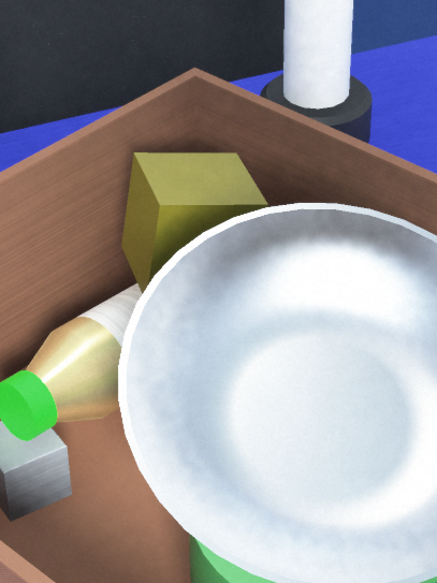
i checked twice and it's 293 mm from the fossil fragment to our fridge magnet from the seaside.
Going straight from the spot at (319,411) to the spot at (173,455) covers 66 mm.
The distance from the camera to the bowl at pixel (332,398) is 611 mm.
